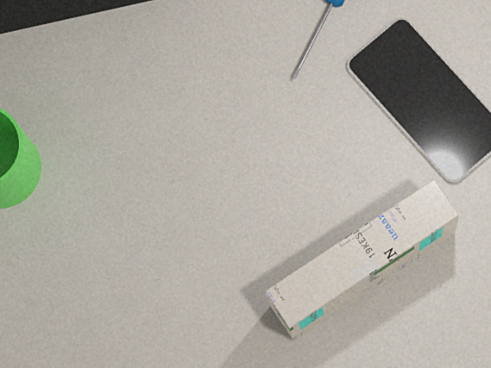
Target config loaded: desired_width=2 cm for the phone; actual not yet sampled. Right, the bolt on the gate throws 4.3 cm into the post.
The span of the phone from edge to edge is 7 cm.
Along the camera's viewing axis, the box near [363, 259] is 163 cm out.
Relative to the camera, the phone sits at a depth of 175 cm.
